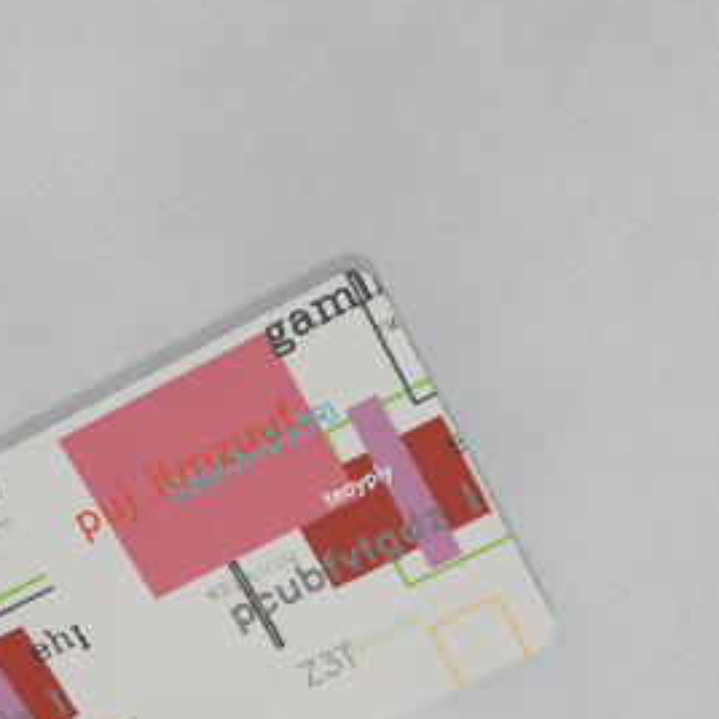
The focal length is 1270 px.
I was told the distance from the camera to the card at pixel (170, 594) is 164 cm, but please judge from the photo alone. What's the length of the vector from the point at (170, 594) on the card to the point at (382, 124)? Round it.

About 6 cm

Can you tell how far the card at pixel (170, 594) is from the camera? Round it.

About 16 cm

